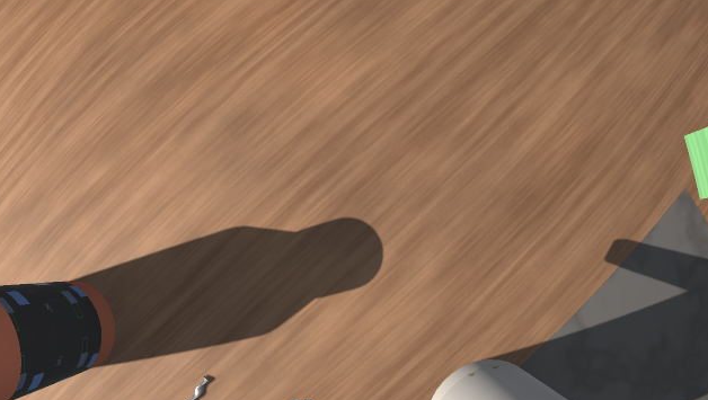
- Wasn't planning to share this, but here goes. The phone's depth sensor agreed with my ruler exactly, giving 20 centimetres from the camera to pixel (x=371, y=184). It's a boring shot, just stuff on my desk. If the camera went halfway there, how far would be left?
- 10 centimetres
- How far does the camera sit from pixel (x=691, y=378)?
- 18.9 centimetres
